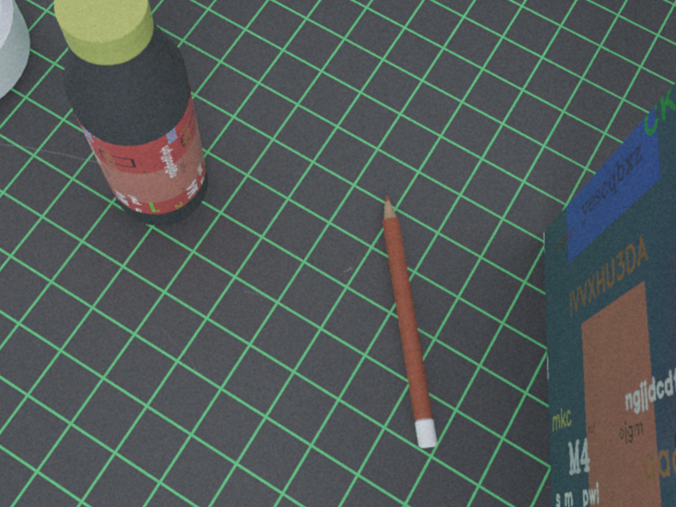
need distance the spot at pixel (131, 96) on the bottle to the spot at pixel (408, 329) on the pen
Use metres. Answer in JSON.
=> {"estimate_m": 0.162}
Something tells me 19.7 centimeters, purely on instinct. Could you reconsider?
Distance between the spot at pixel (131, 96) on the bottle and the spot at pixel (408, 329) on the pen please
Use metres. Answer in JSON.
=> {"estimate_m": 0.162}
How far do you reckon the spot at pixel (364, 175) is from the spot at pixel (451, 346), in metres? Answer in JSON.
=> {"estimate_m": 0.094}
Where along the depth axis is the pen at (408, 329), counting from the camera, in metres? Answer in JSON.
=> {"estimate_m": 0.357}
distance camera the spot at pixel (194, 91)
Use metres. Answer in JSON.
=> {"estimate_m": 0.399}
